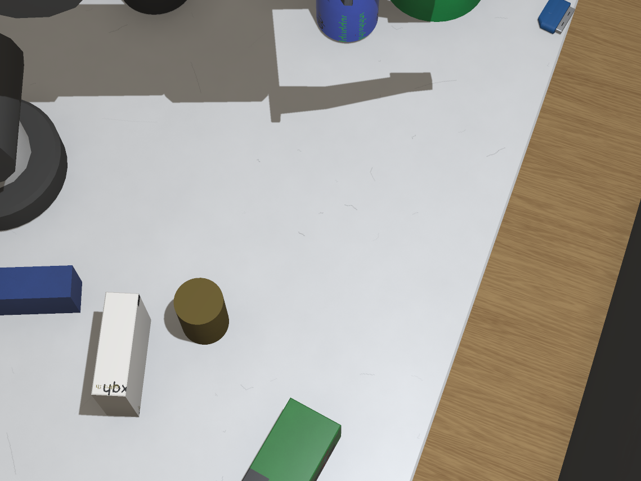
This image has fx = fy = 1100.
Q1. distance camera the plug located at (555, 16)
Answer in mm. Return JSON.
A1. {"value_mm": 1070}

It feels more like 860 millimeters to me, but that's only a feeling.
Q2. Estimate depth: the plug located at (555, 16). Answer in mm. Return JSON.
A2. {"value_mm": 1070}

